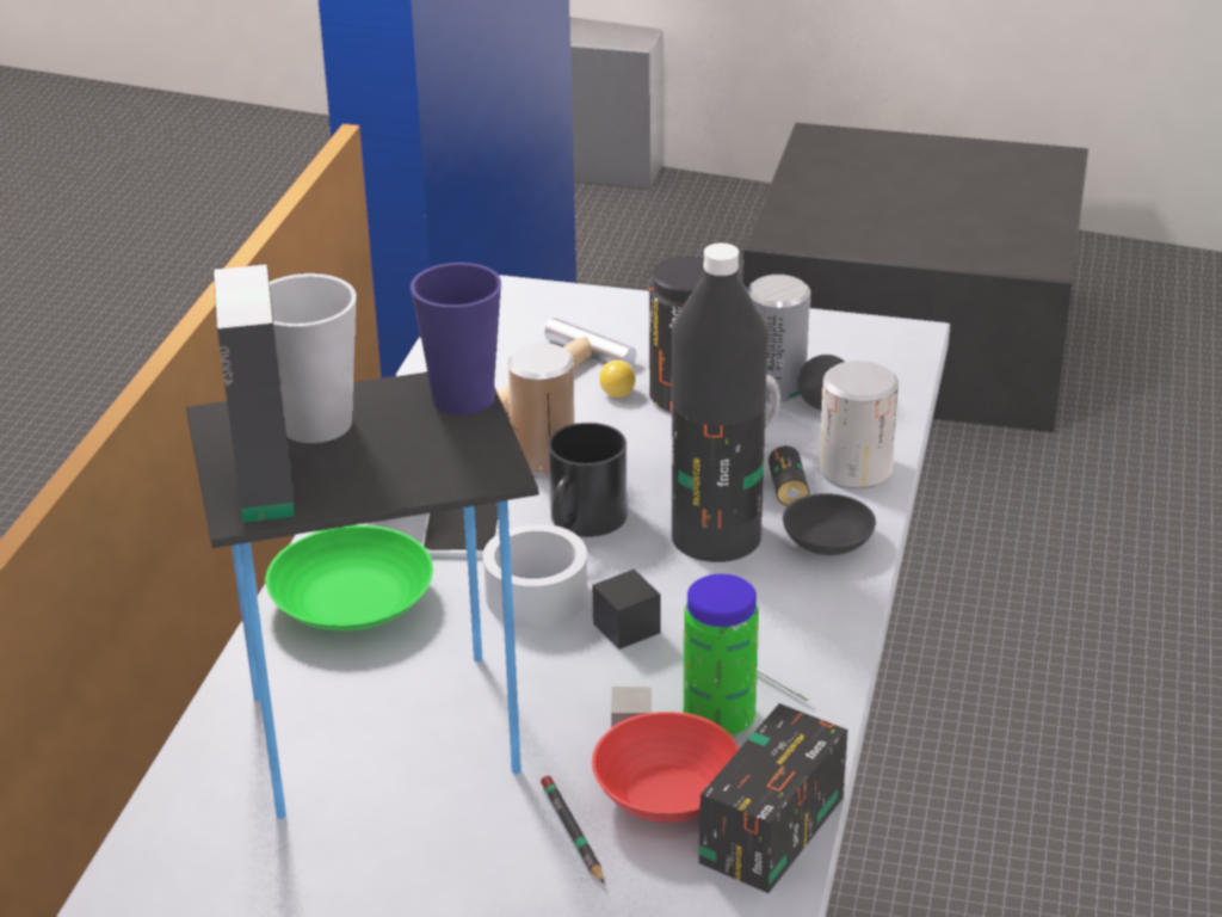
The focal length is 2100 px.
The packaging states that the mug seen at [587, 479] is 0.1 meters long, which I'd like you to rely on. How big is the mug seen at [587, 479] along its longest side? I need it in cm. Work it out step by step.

Real span ≈ 10.0 cm, as given
No estimate is needed, so the answer is 10.0 cm.
